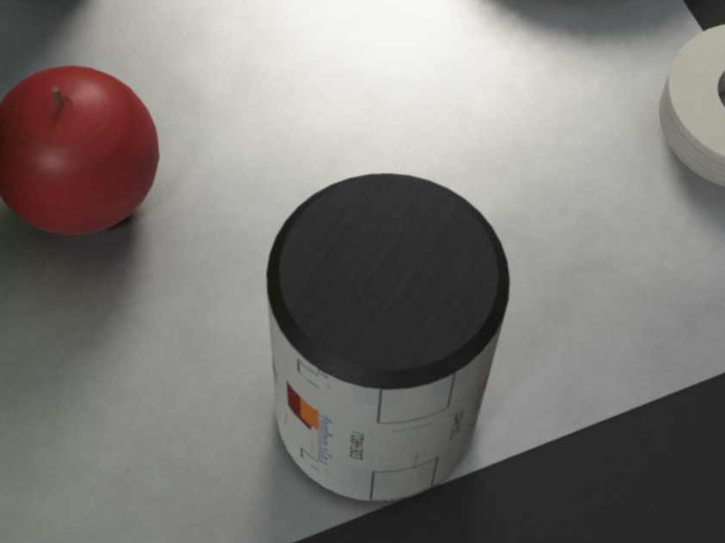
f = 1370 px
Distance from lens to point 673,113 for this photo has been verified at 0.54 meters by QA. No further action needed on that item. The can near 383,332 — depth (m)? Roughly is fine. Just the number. 0.39
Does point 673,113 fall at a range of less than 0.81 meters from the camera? Yes.
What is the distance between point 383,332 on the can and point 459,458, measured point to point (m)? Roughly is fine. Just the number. 0.1
